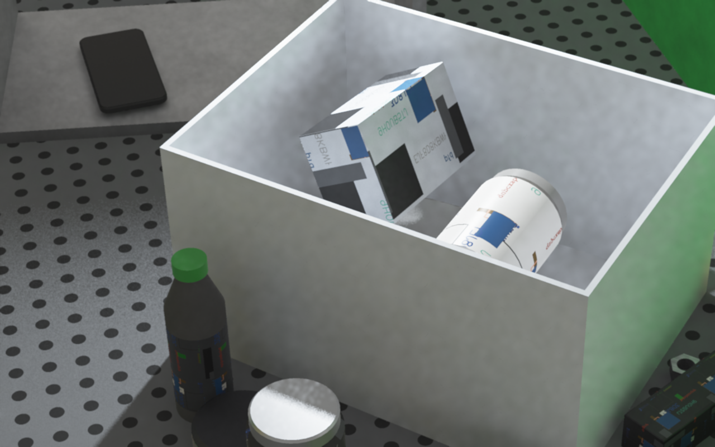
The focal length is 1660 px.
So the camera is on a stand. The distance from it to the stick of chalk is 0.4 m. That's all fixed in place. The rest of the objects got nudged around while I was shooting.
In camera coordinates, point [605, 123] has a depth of 1.53 m.
